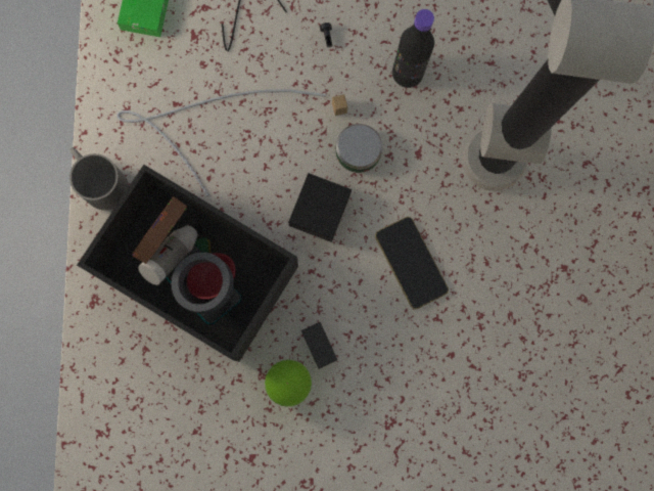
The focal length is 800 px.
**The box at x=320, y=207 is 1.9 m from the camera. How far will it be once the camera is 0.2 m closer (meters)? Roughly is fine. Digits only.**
1.7

